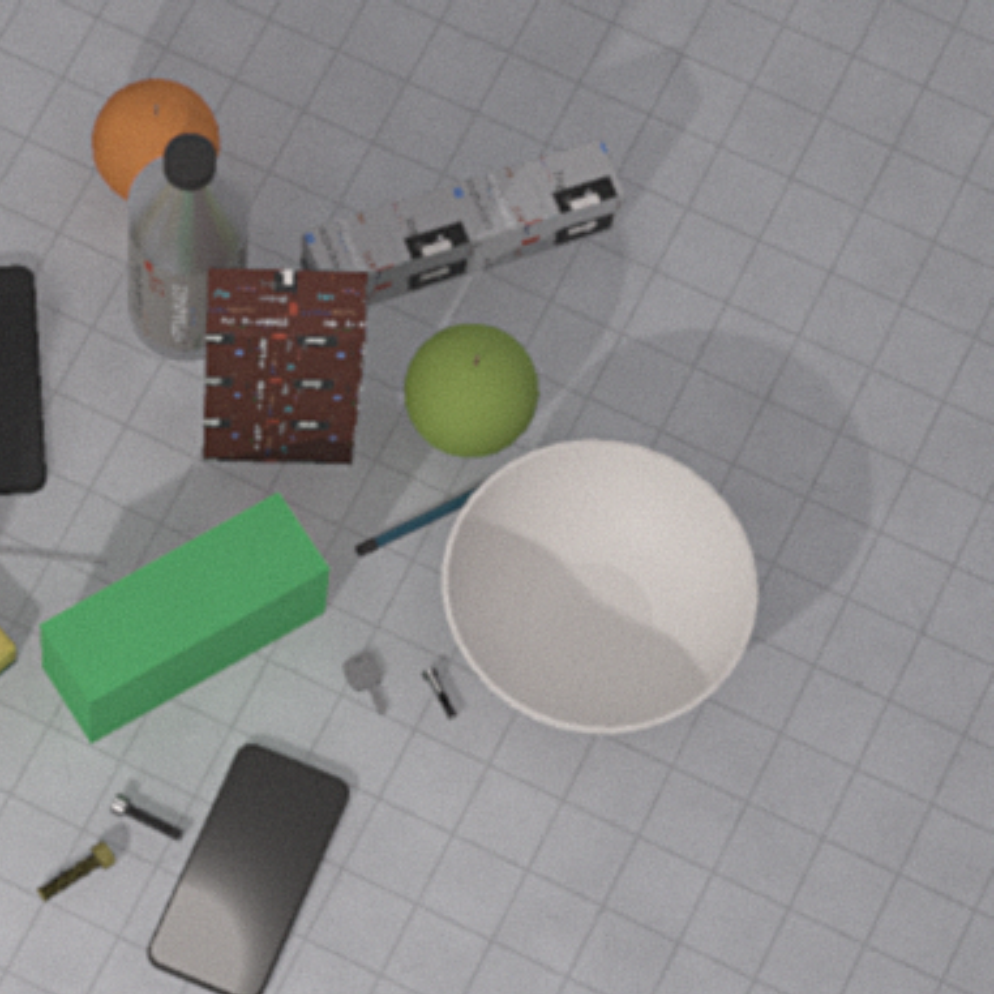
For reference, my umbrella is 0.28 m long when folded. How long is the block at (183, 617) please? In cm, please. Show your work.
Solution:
Distance ≈ 245.8 cm
Edges: (57, 688), (312, 545)
Size in pixels = √((312 - 57)² + (688 - 545)²) = 292 px
Focal length ≈ 4330 px
Actual size = distance × size in pixels / focal length = 245.8 × 292 / 4330 = 16.6 cm
